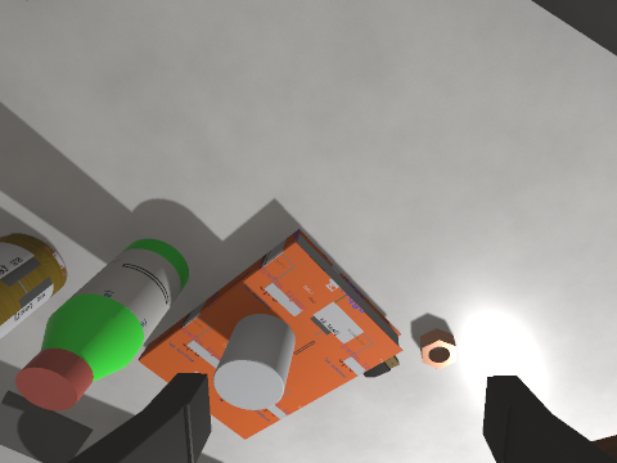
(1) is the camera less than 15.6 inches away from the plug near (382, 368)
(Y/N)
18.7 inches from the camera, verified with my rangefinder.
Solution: N
